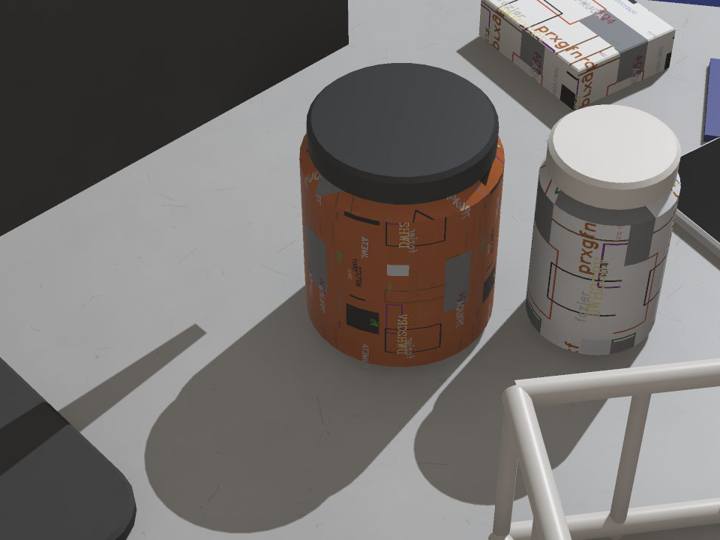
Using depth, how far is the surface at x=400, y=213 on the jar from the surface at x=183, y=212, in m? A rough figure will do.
0.18

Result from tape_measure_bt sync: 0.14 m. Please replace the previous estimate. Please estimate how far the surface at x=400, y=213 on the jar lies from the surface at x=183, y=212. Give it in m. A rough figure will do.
0.14

